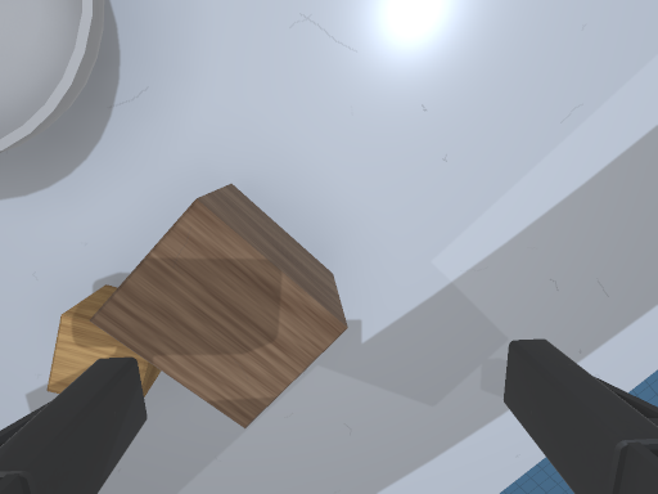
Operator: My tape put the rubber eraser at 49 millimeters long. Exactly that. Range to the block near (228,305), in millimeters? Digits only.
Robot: 116
